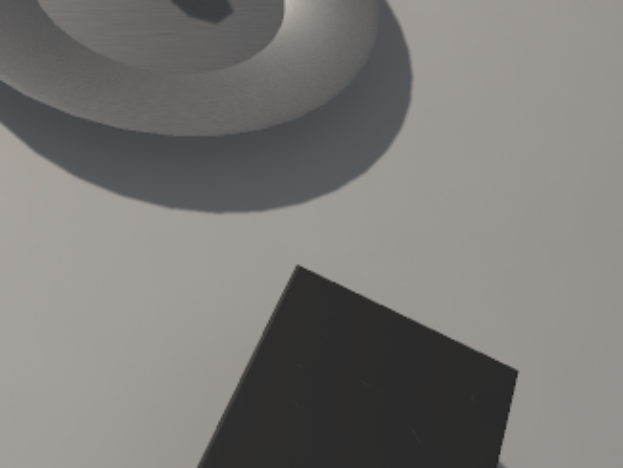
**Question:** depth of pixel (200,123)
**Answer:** Estimated at 258 millimeters.

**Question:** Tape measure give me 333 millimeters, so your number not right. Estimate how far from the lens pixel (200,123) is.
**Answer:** Depth: 333 millimeters.

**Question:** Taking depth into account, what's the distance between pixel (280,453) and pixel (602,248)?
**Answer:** 235 millimeters

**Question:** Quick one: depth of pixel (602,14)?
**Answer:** 496 millimeters.

